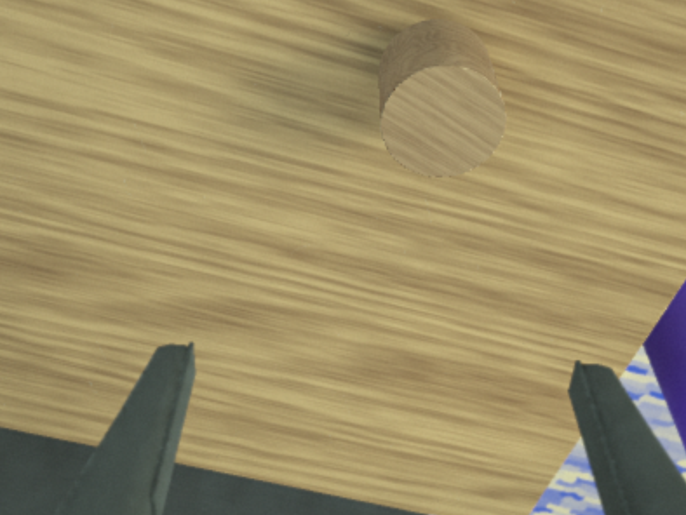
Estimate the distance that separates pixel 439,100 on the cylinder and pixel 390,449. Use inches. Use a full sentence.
From pixel 439,100 on the cylinder to pixel 390,449 it is 11.2 inches.
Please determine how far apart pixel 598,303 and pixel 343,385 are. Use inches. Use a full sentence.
The vector from pixel 598,303 to pixel 343,385 has a length of 6.3 inches.
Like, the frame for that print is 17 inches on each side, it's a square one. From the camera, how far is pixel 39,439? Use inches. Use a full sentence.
The range from the camera to pixel 39,439 is 30.7 inches.
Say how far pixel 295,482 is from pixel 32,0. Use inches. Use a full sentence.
The distance from pixel 295,482 to pixel 32,0 is 14 inches.
